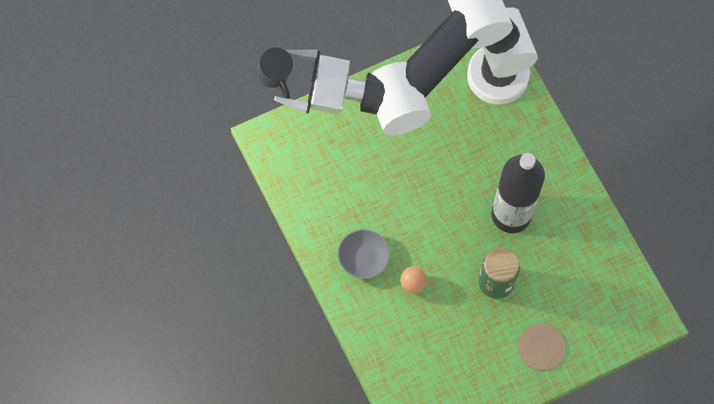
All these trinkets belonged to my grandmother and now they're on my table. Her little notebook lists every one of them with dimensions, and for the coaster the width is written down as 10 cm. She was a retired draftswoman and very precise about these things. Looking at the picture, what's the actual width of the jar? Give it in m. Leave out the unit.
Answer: 0.08
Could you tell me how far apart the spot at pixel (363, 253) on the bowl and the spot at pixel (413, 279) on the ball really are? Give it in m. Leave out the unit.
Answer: 0.14
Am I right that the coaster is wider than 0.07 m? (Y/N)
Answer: Y
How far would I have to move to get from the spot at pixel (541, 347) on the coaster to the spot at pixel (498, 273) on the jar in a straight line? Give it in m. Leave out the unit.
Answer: 0.2
